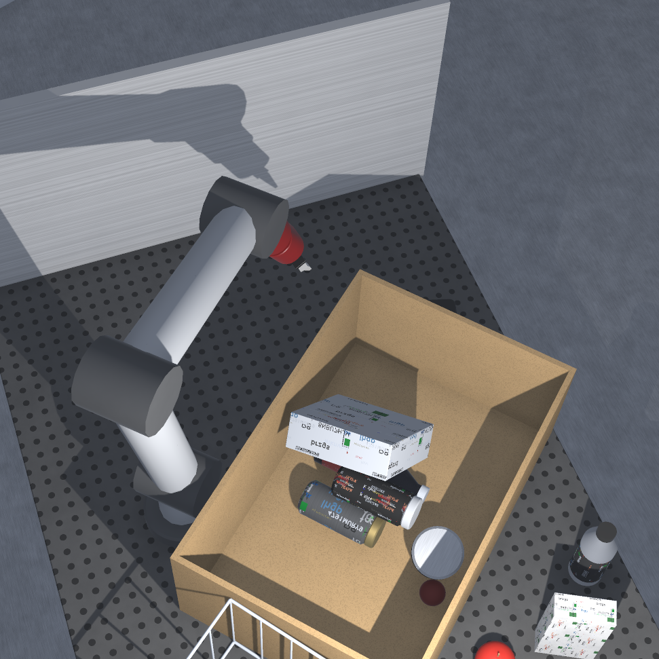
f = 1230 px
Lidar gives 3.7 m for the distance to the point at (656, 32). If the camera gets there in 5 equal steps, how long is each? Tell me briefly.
Going by the figure you gave, it's 0.74 m.
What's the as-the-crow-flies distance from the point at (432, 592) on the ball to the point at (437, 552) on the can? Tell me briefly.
I get 0.06 m.
